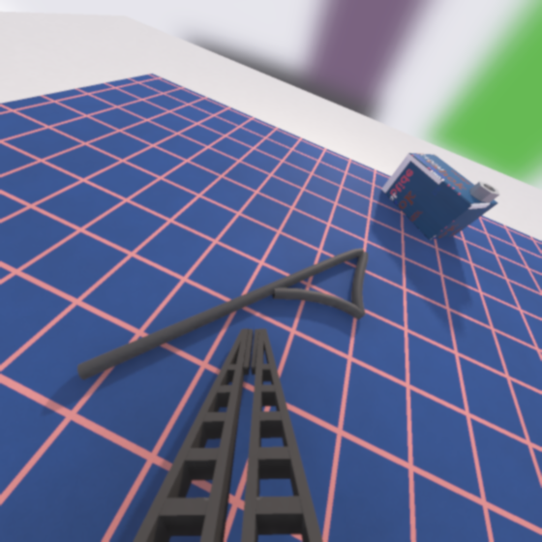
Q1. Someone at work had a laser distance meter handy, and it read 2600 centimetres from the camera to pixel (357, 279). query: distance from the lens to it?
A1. Roughly 13.9 centimetres. The 2600 centimetres figure must have the wrong number or unit.

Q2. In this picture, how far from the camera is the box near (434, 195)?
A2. 18.6 centimetres

